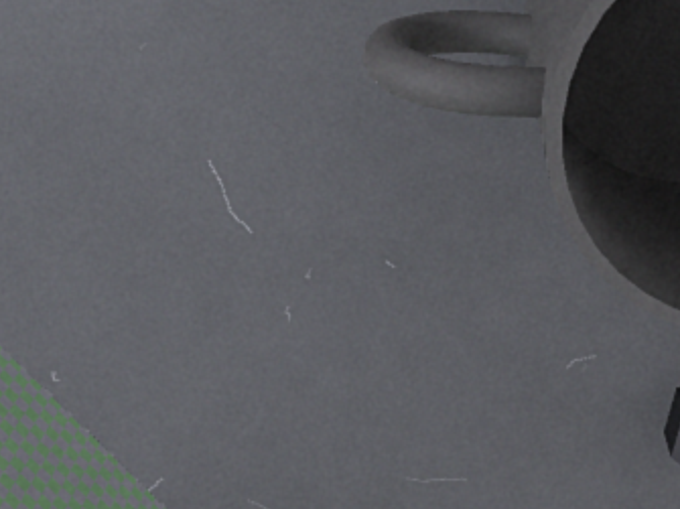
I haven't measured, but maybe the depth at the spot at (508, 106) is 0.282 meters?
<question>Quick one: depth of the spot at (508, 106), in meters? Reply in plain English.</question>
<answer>Around 0.227 m.</answer>
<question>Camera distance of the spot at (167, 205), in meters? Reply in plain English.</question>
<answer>I'd estimate 0.326 m.</answer>
